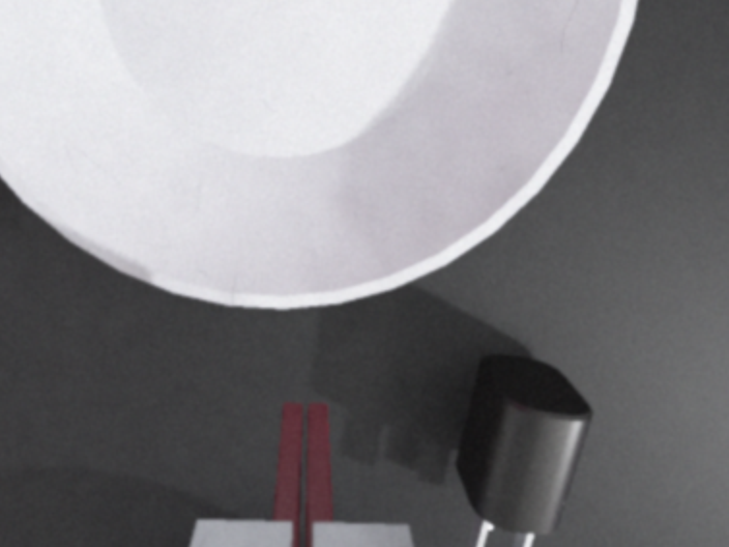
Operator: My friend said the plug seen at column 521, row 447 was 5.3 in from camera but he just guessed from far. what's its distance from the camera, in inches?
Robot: 6.2
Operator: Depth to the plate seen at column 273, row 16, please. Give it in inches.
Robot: 5.7
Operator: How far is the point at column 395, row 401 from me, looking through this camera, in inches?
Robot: 7.3
